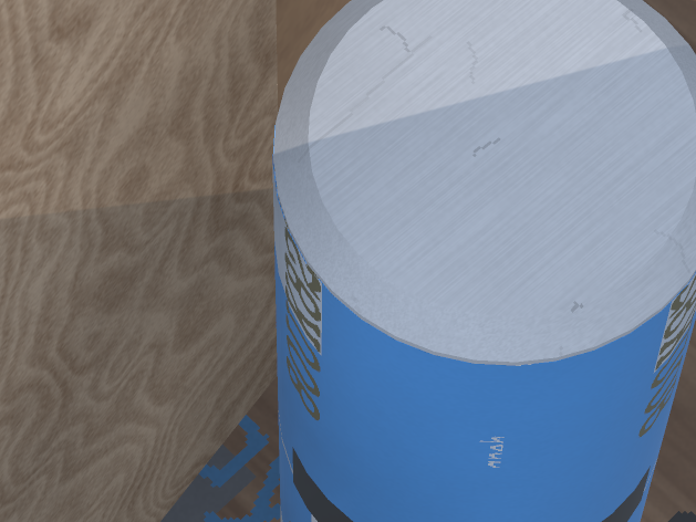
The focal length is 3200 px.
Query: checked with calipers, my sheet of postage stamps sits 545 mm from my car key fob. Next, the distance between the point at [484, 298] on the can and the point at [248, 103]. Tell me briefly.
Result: Roughly 61 mm.
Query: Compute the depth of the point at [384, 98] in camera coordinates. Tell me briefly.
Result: Maybe 369 mm.
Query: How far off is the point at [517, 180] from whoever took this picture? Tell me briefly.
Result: About 365 mm from the camera.
